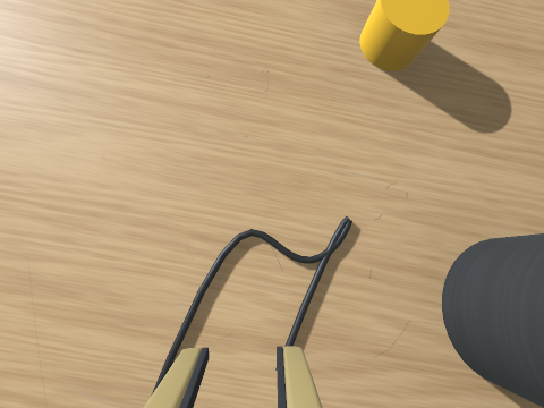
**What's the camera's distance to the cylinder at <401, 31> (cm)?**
14.8

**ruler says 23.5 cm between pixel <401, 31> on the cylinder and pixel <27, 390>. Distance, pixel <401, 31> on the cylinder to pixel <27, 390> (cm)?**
23.5

